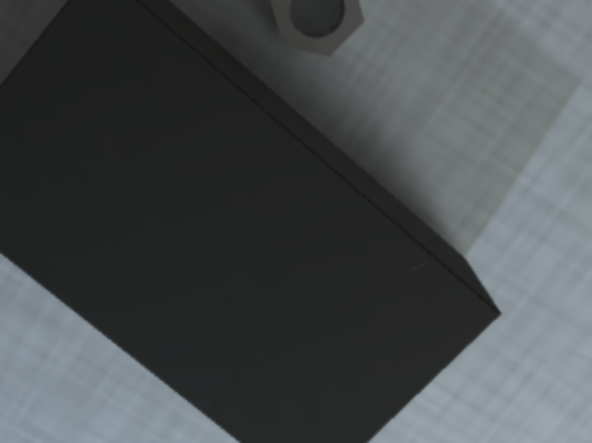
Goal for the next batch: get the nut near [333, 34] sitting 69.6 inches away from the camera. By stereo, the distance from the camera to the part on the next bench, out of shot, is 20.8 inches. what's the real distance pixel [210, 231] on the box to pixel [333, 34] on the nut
3.6 inches

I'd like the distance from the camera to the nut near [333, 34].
14.7 inches

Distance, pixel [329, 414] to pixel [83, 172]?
5.1 inches

